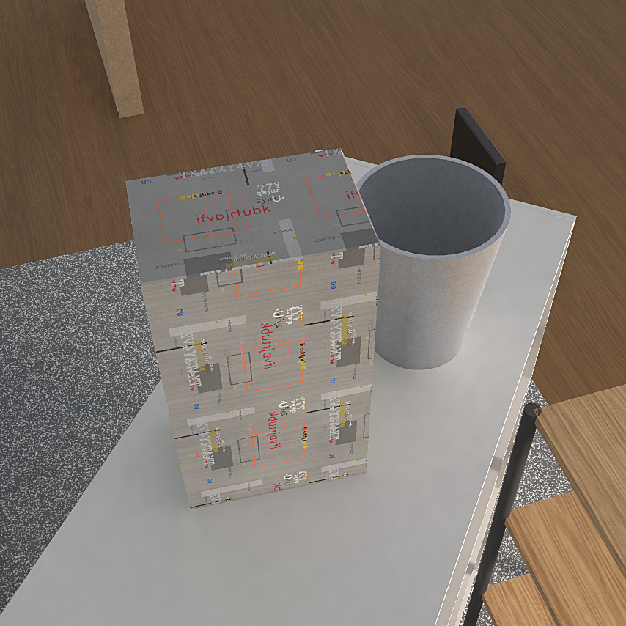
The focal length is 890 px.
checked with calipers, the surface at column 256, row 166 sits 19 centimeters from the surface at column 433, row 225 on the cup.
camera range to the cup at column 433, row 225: 59.5 centimeters
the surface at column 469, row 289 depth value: 53.6 centimeters
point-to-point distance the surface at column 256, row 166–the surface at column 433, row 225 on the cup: 19 centimeters
